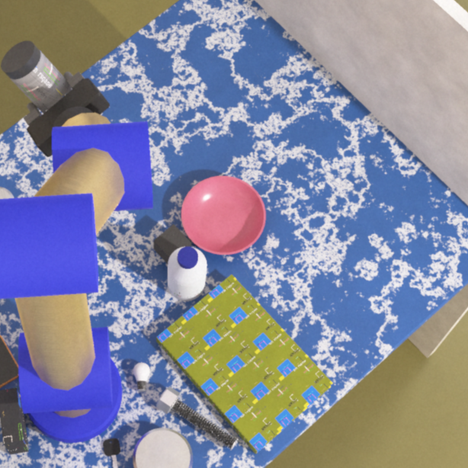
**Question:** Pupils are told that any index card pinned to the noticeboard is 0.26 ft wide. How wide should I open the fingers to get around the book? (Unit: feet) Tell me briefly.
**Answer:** Maybe 0.5 ft.

